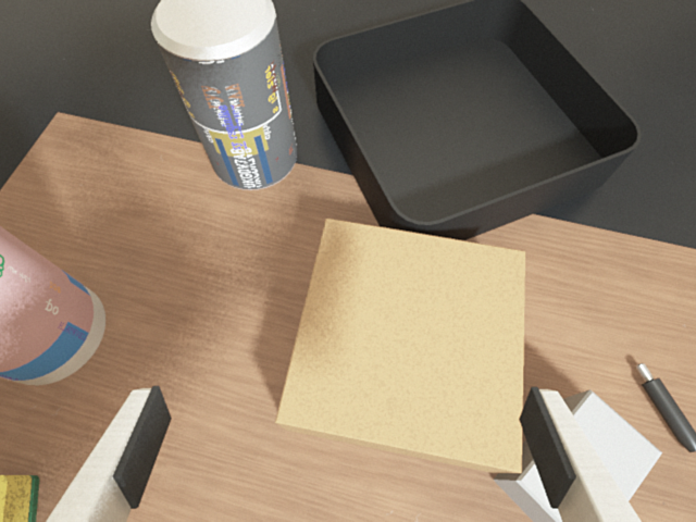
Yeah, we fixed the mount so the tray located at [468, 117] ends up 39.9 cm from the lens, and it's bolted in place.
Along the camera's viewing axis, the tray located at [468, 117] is 39.9 cm out.
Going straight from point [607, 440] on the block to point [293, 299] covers 21.5 cm.
